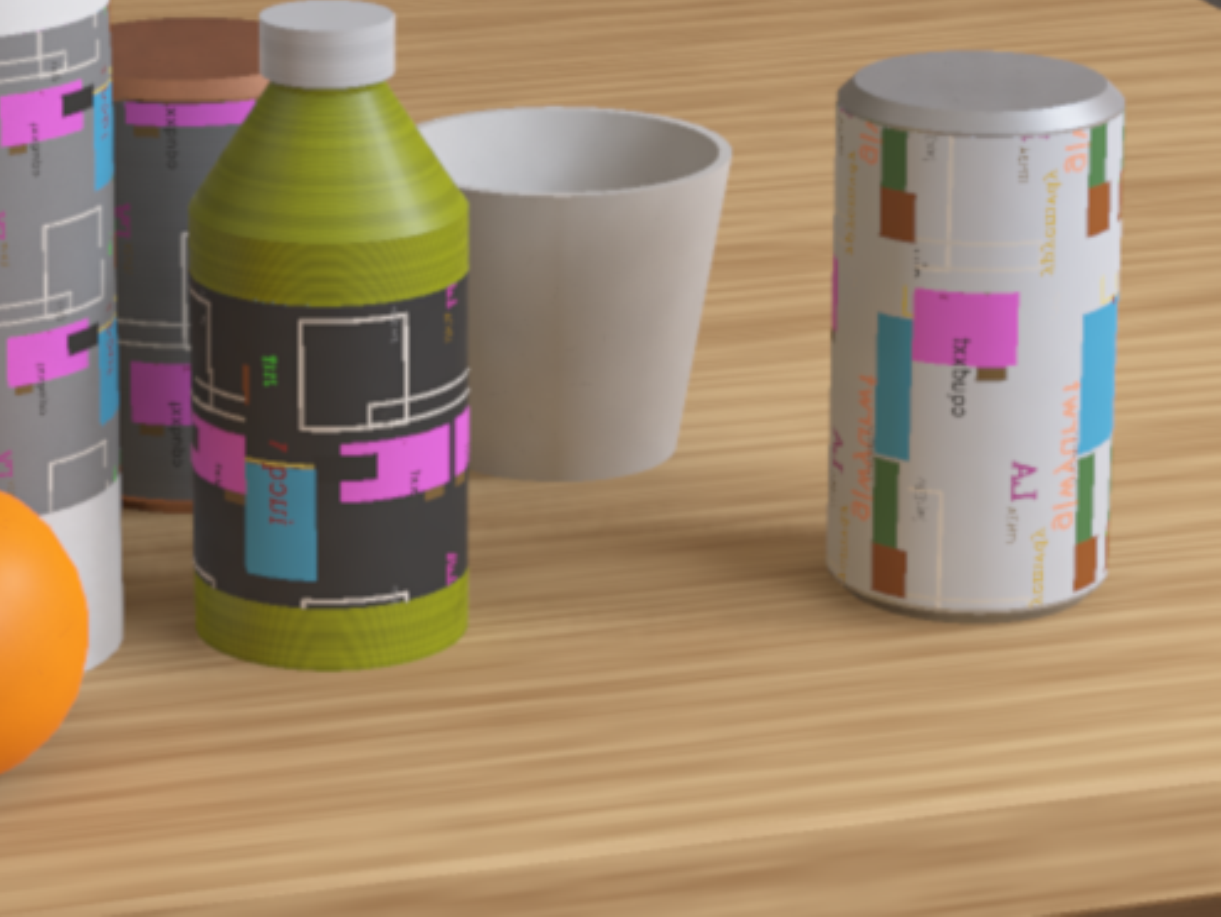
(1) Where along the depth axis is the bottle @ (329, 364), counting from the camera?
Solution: ~43.6 inches.
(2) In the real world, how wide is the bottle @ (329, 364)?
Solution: ~2.4 inches.
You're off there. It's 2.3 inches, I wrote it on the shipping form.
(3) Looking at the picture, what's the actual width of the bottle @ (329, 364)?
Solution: 2.3 inches.
